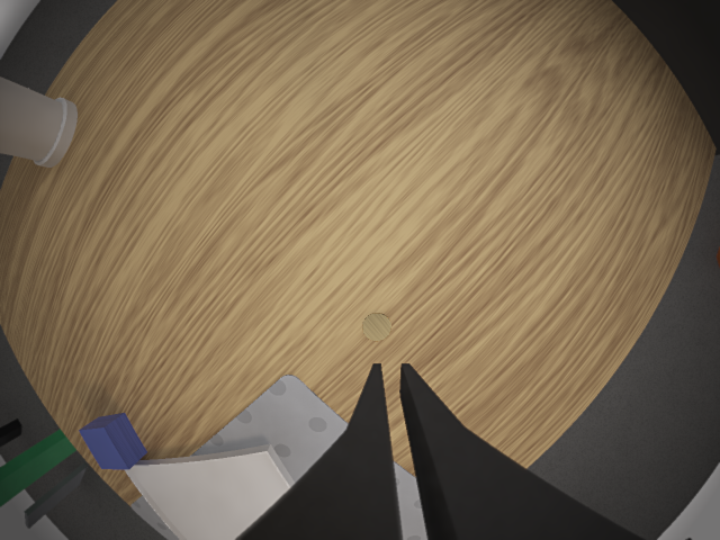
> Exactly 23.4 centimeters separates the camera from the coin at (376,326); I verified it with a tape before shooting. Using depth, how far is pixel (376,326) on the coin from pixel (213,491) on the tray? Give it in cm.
I get 26.4 cm.
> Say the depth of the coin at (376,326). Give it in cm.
23.4 cm from the camera.
